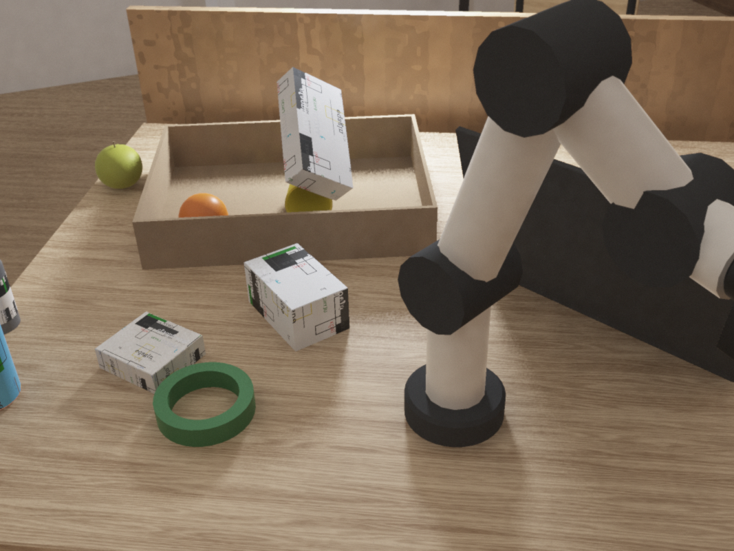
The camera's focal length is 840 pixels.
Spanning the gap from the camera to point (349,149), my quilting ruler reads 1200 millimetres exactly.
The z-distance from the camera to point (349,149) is 1200 millimetres.
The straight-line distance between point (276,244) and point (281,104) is 183 millimetres.
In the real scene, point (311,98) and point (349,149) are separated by 174 millimetres, point to point.
